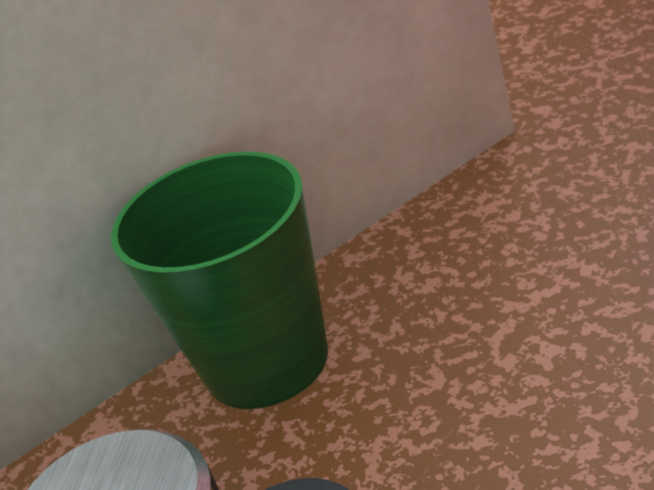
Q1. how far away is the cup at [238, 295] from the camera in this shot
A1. Close to 19.3in.

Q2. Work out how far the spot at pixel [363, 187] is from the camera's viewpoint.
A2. Close to 24.4in.

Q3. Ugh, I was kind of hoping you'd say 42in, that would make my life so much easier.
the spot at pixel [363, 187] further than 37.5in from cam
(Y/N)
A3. N.

